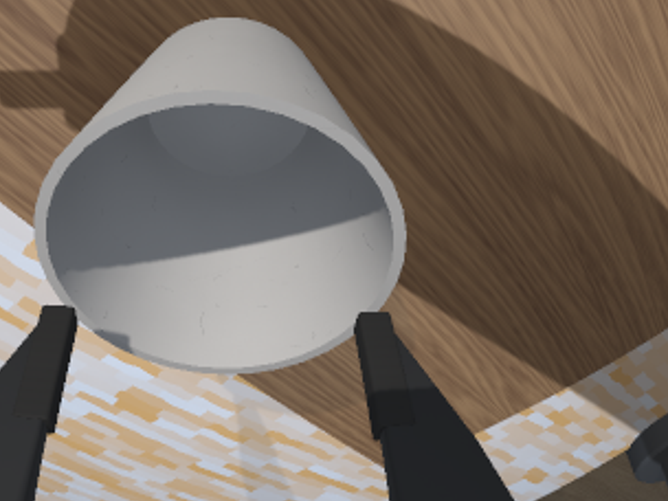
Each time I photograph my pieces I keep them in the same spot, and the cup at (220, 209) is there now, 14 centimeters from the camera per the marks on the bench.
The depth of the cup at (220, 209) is 14 centimeters.
